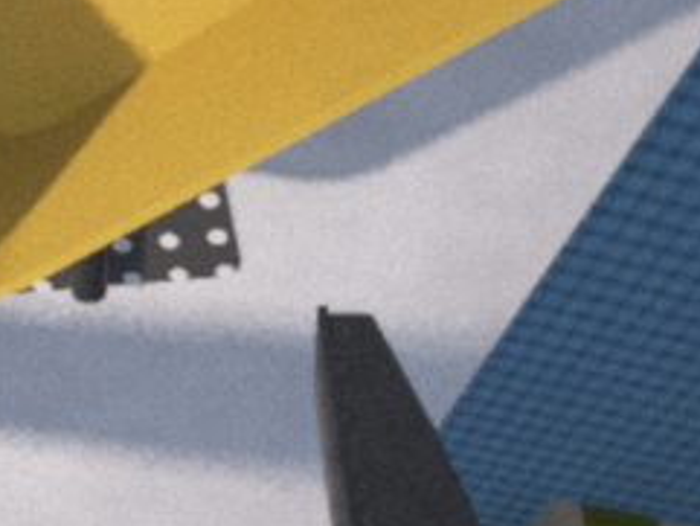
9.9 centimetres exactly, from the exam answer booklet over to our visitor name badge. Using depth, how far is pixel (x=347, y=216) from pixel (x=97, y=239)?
12.5 centimetres
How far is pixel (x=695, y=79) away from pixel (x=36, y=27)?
92.6 centimetres
